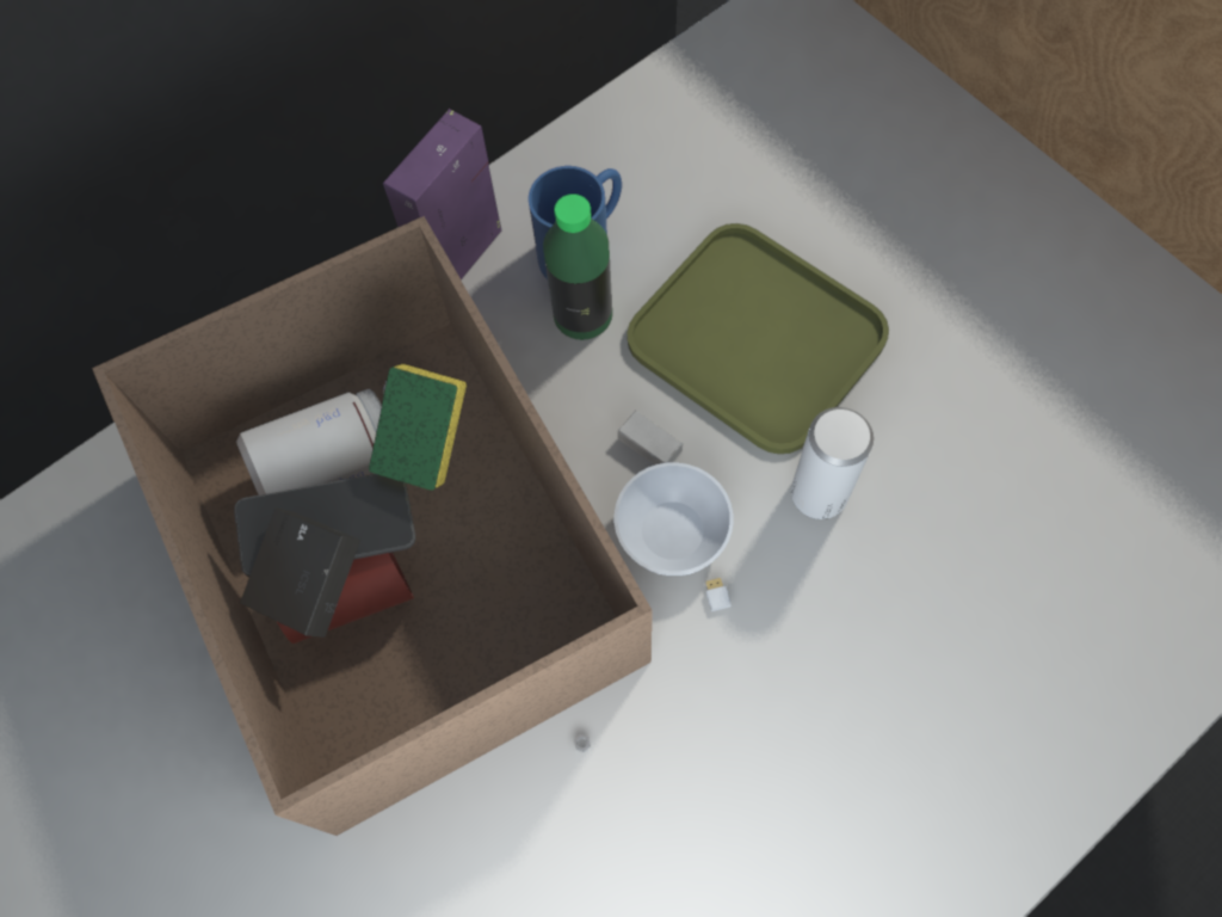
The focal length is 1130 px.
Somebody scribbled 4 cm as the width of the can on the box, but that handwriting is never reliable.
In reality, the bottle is 6 cm wide.
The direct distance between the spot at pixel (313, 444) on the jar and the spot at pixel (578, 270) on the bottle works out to 28 cm.
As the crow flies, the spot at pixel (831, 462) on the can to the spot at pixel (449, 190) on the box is 42 cm.
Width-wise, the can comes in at 5 cm.
